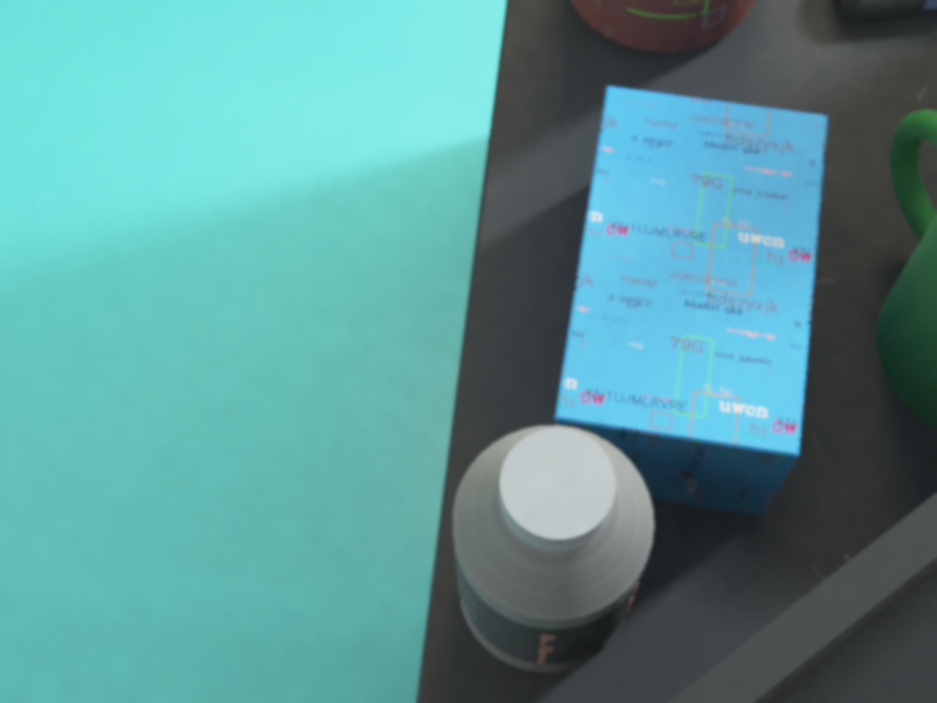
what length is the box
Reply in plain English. close to 5.3 inches
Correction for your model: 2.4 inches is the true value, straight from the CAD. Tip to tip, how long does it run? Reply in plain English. 2.4 inches.
